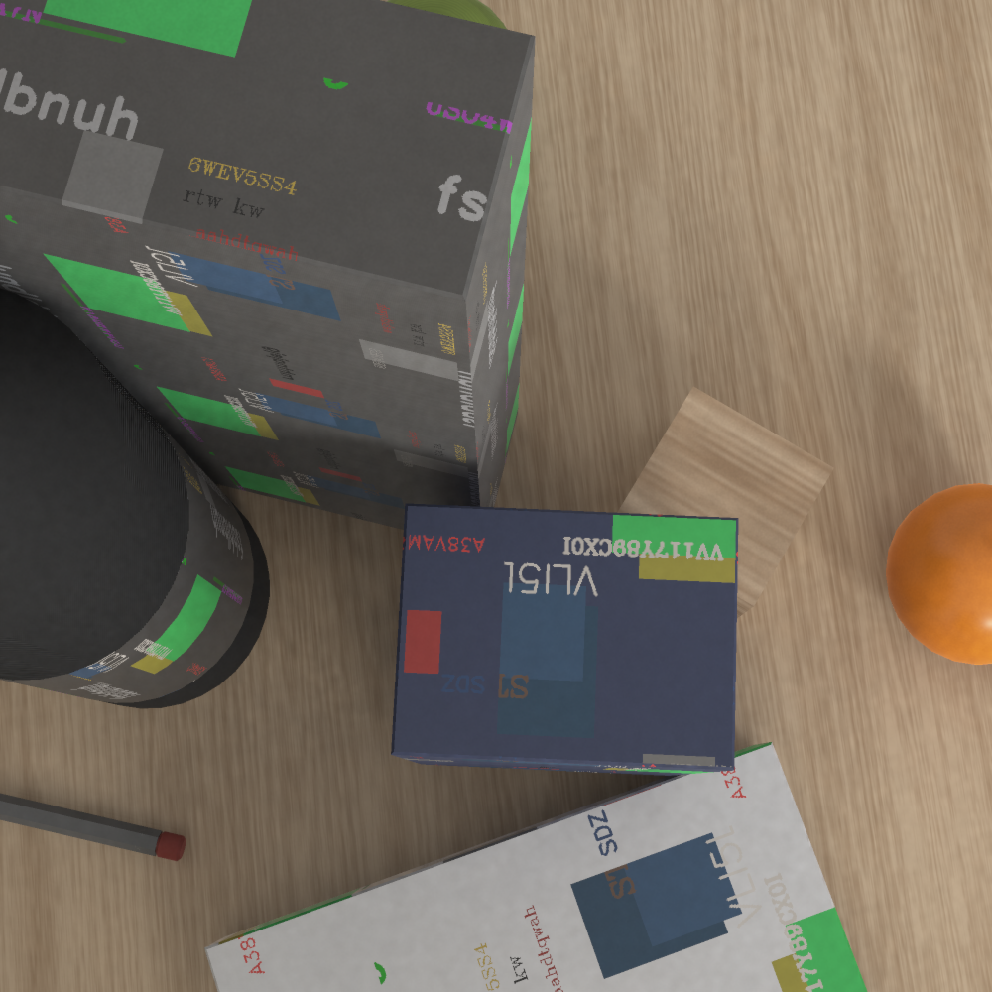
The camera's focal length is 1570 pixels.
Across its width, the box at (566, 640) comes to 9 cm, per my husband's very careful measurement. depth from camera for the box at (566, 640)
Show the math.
Physical span: about 9.0 cm (as stated)
Edges: (398, 633), (735, 648)
Apparent span = sqrt((735 - 398)^2 + (648 - 633)^2) = 337 px
Depth = focal length * physical span / apparent span = 1570 * 9.0 / 337 = 41.9 cm
